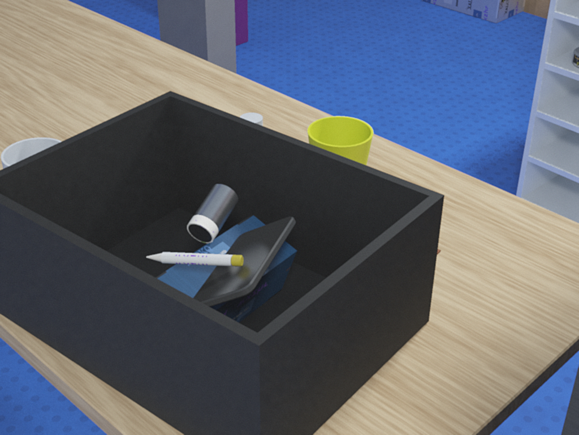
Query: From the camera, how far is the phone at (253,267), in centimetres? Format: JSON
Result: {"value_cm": 86.3}
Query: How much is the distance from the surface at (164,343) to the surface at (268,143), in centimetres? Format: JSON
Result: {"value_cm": 31.4}
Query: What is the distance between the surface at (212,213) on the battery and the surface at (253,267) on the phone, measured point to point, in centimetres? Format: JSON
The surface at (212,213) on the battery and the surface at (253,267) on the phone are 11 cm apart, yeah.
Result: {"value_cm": 11}
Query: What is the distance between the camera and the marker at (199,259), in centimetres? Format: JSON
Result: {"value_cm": 80.8}
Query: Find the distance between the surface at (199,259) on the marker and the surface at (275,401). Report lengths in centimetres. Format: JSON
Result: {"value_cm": 16.9}
